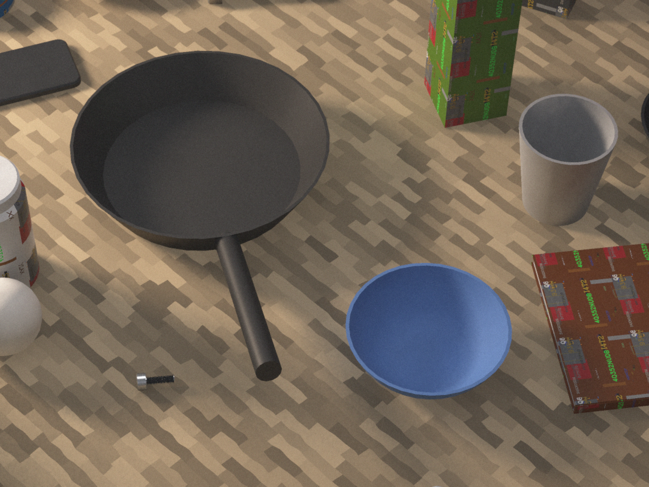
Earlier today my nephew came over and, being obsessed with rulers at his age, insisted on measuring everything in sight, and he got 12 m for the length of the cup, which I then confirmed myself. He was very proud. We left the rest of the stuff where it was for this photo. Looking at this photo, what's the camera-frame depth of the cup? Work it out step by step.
12 m can't be right, so I'll go by the picture.
True size ≈ 12.0 cm
Opposite edges: (531, 216), (582, 96)
Apparent size = sqrt((582 - 531)^2 + (216 - 96)^2) = 130 px
Focal length ≈ 1670 px
Depth = focal length * true size / apparent size = 1670 * 12.0 / 130 = 154.2 cm
